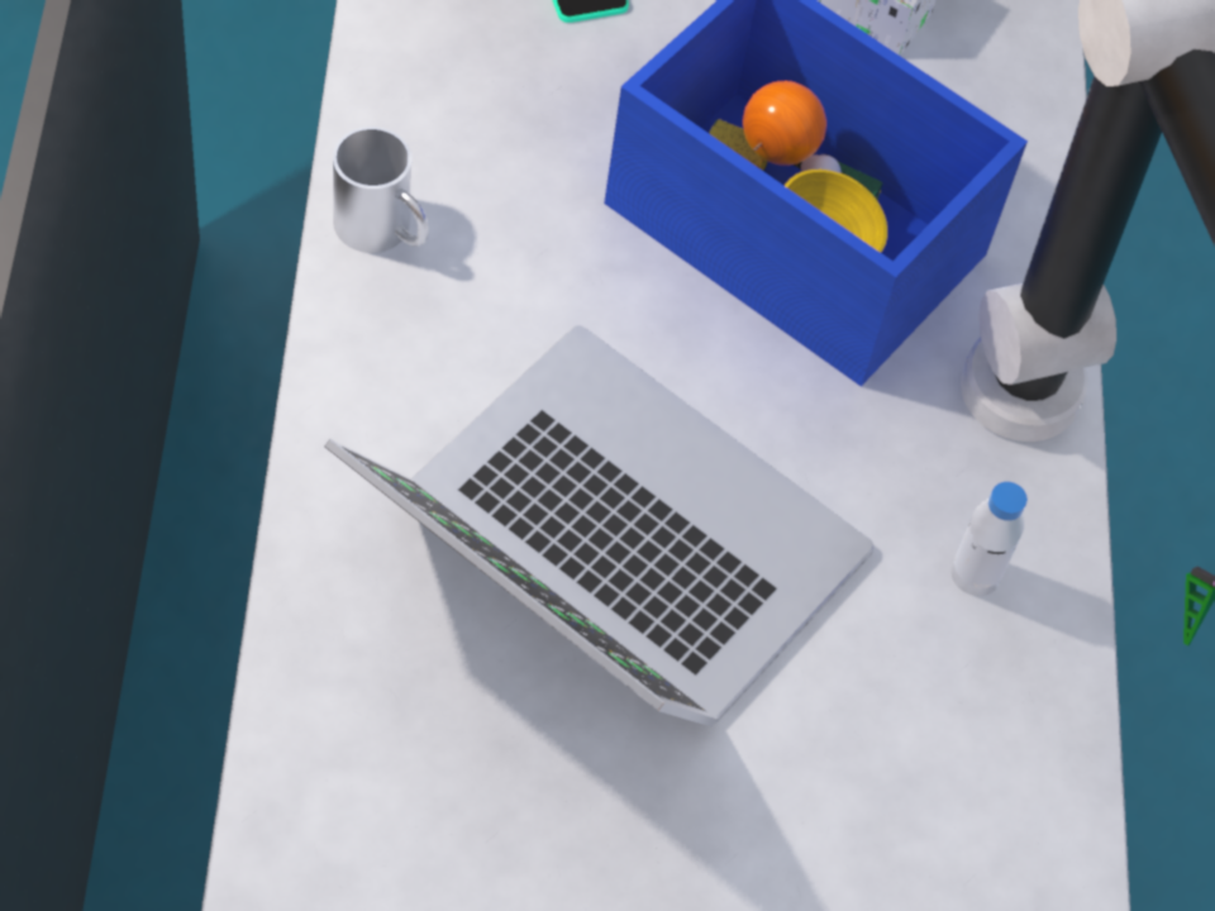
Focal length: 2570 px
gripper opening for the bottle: 0.04m
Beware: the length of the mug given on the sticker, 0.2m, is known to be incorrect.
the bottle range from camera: 2.13m
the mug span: 0.11m
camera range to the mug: 2.26m
